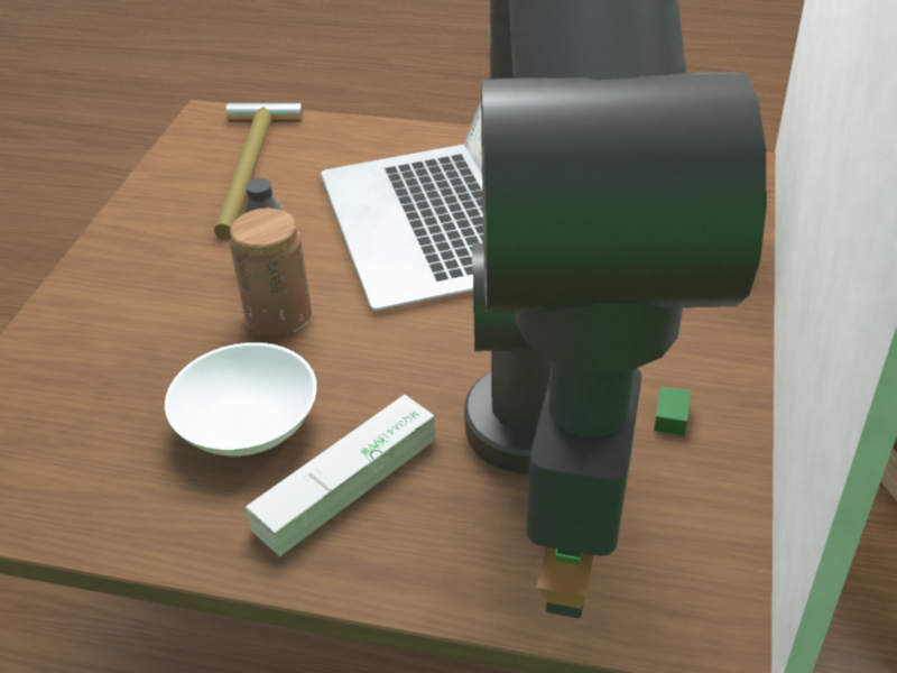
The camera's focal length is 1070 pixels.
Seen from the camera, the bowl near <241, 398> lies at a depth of 115.8 cm.
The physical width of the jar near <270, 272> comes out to 7.7 cm.
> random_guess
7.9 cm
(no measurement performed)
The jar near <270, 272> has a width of 7.7 cm.
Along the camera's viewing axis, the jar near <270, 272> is 116.9 cm out.
